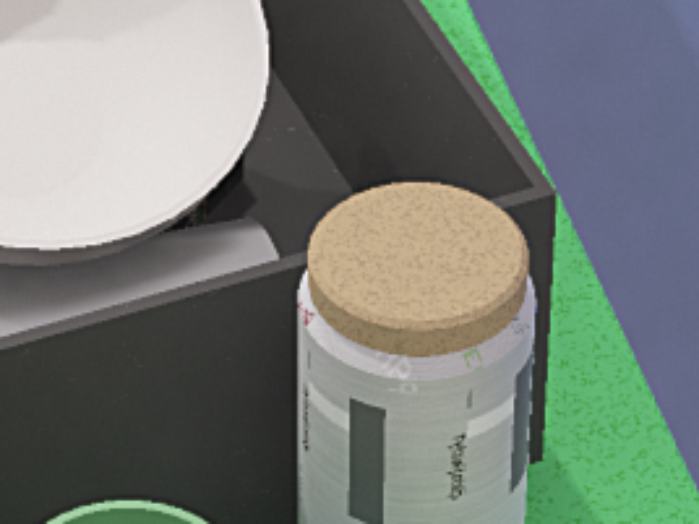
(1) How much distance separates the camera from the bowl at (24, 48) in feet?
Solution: approx. 5 feet
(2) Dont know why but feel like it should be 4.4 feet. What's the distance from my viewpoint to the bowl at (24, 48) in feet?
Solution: approx. 5 feet
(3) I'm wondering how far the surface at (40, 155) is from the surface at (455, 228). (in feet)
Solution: approx. 0.7 feet
